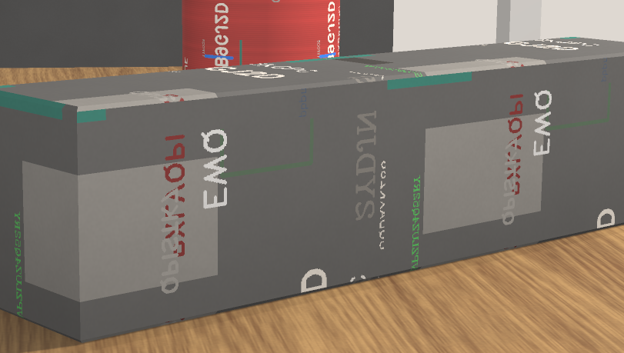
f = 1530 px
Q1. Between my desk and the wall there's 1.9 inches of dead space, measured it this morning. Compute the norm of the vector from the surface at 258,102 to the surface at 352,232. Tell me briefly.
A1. 1.6 inches or so.

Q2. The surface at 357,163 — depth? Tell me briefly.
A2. Roughly 12.7 inches from the viewpoint.

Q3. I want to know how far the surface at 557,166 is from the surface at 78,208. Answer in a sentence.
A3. That's roughly 5.3 inches.

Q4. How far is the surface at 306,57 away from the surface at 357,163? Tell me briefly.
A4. Close to 5.7 inches.

